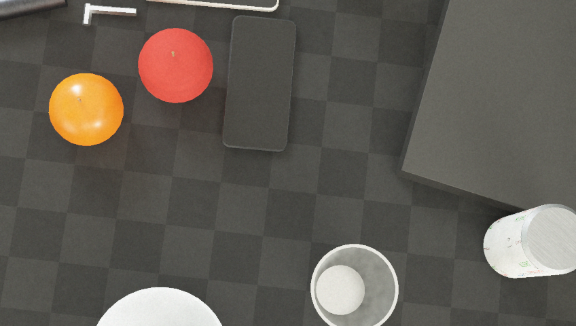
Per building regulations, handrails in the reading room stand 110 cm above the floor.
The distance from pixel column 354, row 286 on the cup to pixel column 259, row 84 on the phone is 23.8 cm.
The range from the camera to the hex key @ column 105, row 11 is 87.1 cm.
